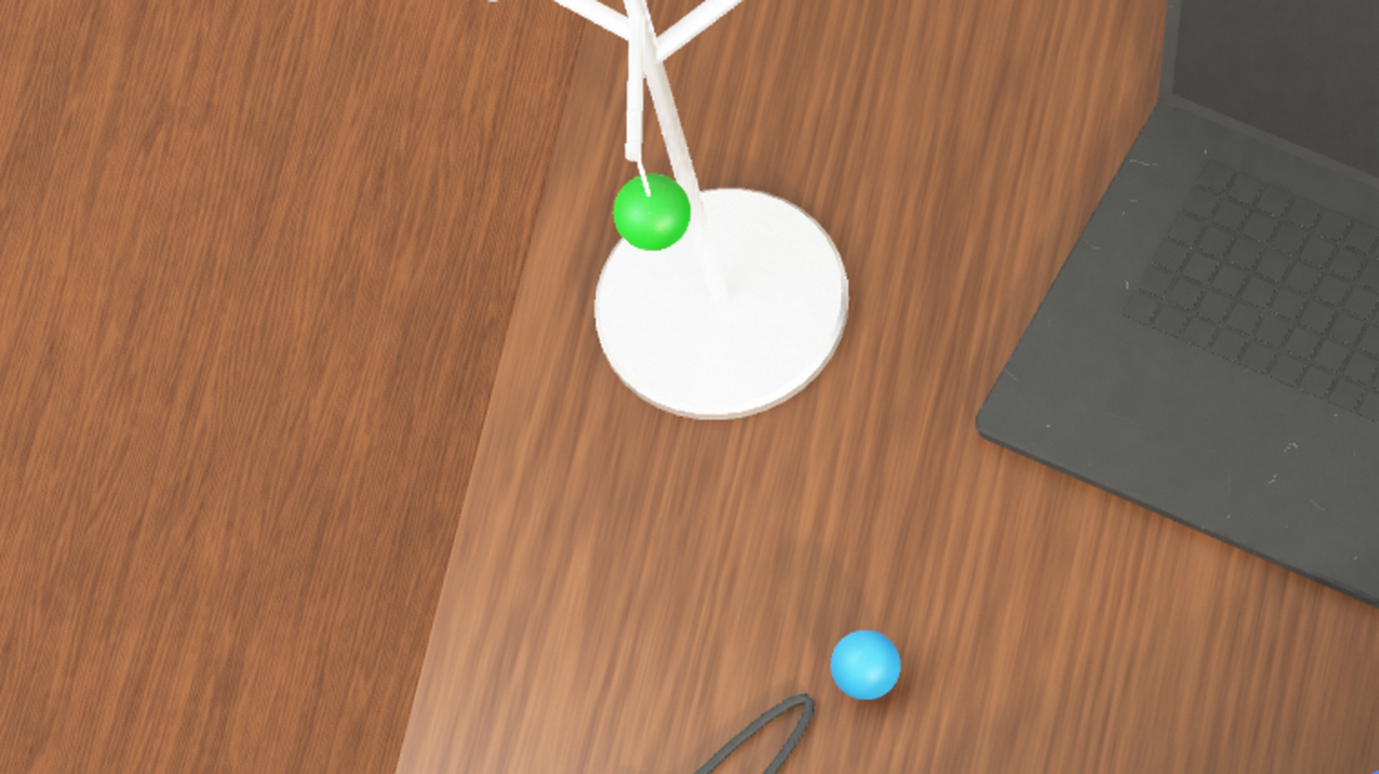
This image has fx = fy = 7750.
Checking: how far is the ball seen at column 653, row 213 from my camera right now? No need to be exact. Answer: 425 centimetres.
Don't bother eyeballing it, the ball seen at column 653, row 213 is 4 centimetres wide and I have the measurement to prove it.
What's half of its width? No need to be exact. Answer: 2 centimetres.
